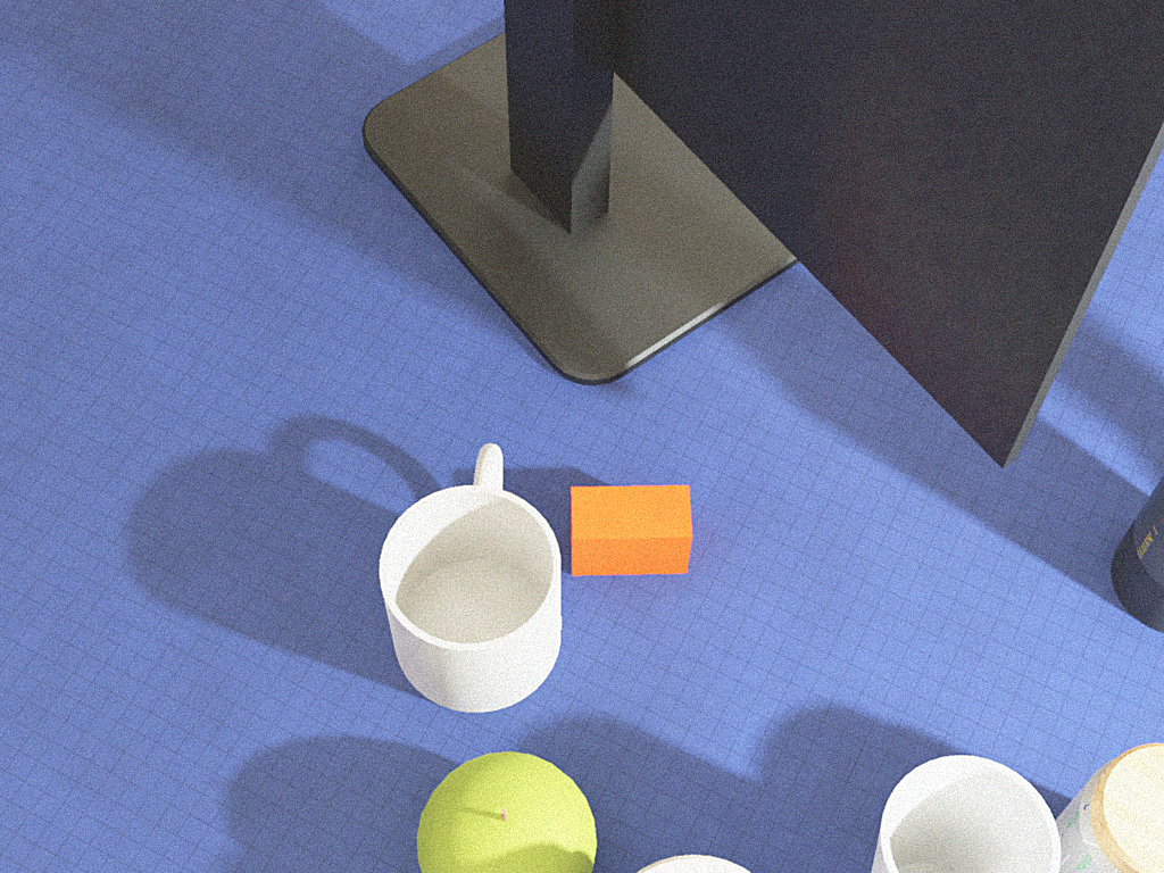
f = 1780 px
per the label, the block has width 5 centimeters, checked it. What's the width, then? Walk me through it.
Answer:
Real size = 5.0 cm (as stated)
There's nothing to calculate: the width is 5.0 cm.
